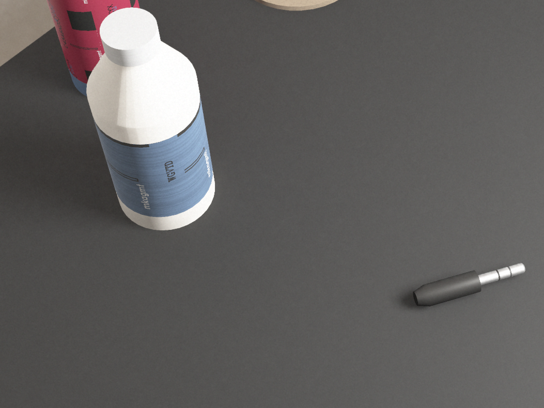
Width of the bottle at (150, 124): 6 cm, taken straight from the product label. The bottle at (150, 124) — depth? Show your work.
Real size = 6.0 cm (as stated)
Opposite edges: (97, 131), (201, 105)
Apparent size = √((201 − 97)² + (131 − 105)²) = 107 px
Focal length ≈ 1070 px
Depth = focal length × real size ÷ apparent size = 1070 × 6.0 ÷ 107 = 60.0 cm
